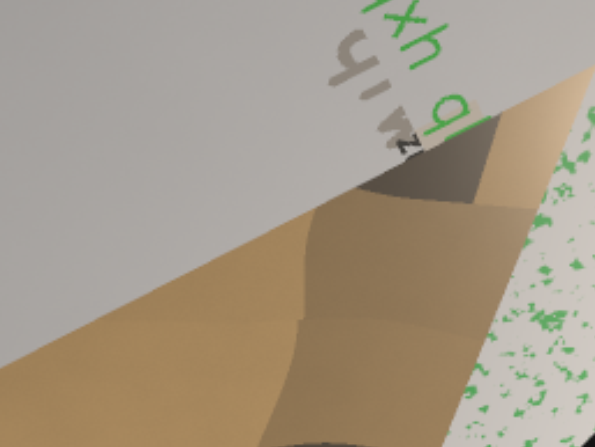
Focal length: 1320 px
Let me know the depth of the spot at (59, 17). Approximately 0.212 m
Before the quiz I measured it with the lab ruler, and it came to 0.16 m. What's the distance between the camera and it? 0.16 m
